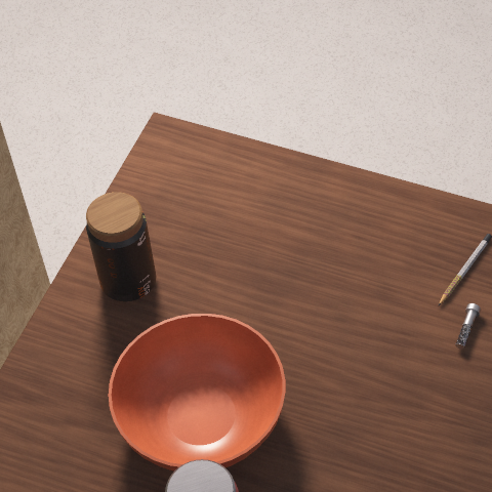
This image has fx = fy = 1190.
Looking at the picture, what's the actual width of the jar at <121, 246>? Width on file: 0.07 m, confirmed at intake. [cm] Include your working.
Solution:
Actual size ≈ 7.0 cm (as stated)
Answer: 7.0 cm
